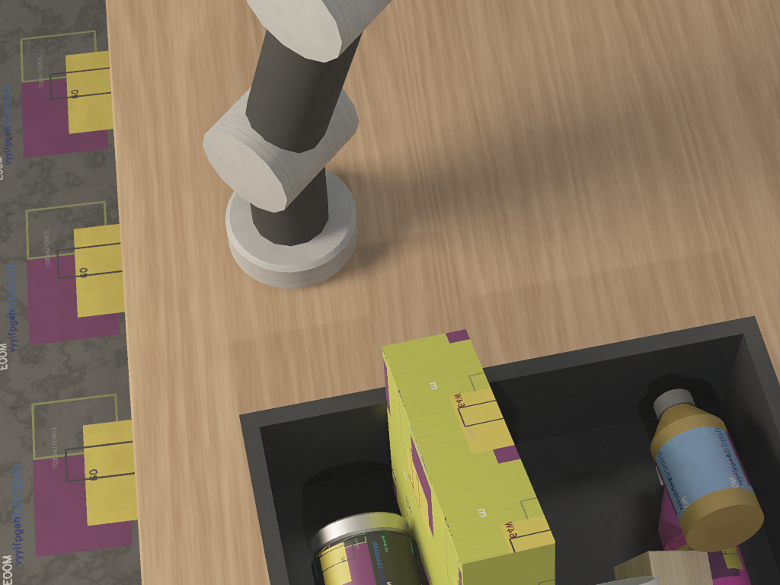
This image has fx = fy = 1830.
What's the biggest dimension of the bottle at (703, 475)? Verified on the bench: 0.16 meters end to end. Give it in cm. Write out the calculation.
Real size = 16.0 cm (from the question)
So the length is 16.0 cm.
